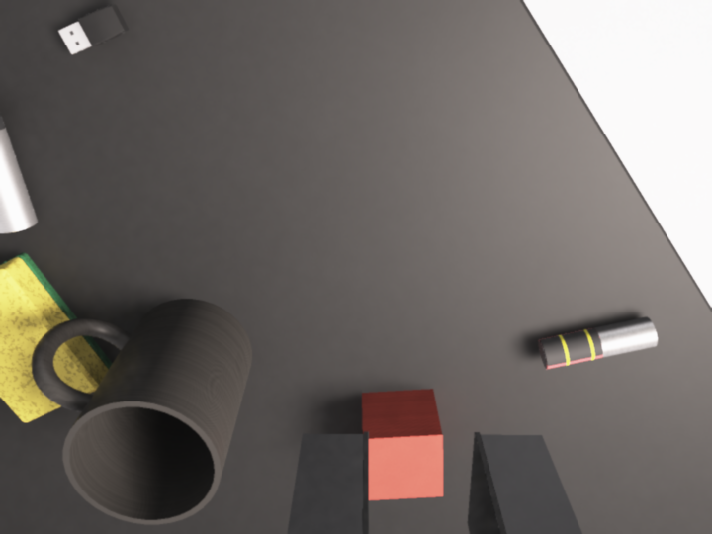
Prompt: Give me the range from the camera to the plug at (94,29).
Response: Roughly 12 in

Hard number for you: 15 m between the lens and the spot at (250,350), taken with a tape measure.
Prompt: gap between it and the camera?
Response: It looks closer to 15 in, so I'd double-check that 15 m.

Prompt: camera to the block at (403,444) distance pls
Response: Roughly 14 in

